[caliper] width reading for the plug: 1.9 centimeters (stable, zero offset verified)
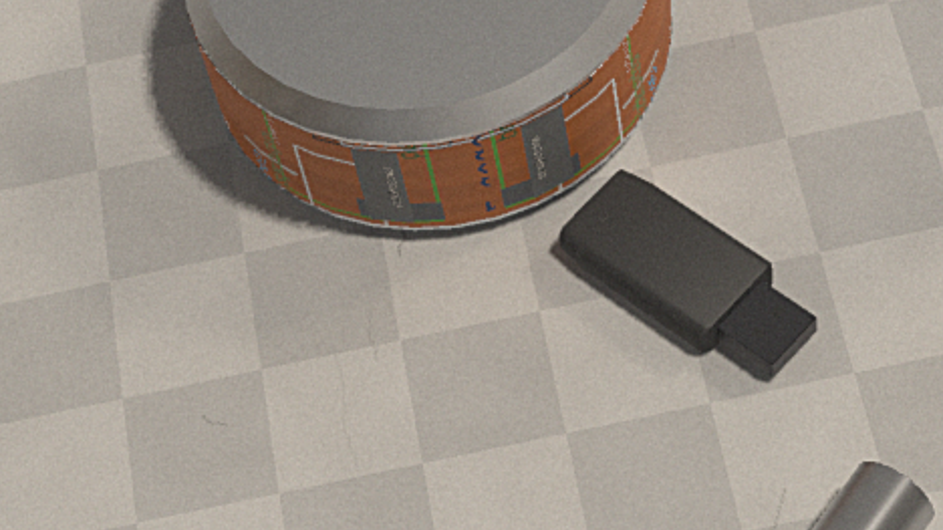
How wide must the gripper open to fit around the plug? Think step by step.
Real size ≈ 1.9 cm, as given
There's nothing to calculate: the width is 1.9 cm.
